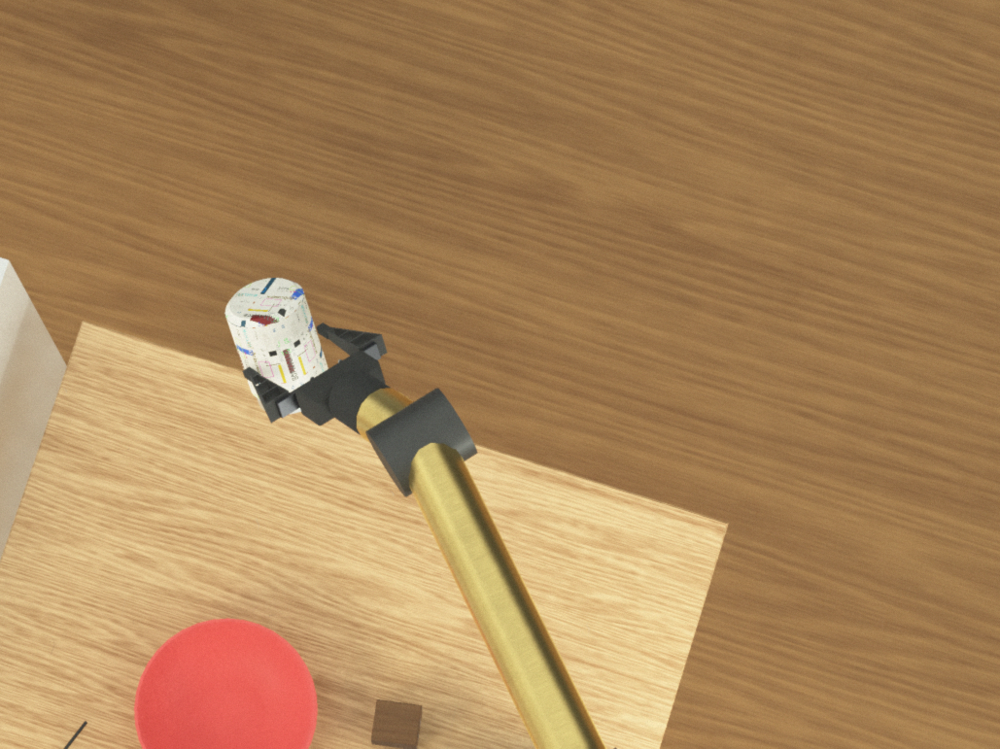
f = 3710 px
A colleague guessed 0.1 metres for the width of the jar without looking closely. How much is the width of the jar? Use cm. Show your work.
Distance from the camera: about 365.0 cm
Edge pixels: (237, 348), (313, 323)
Span in pixels = sqrt((313 - 237)^2 + (348 - 323)^2) = 80 px
Actual span = distance from the camera * span in pixels / focal length = 365.0 * 80 / 3710 = 7.9 cm
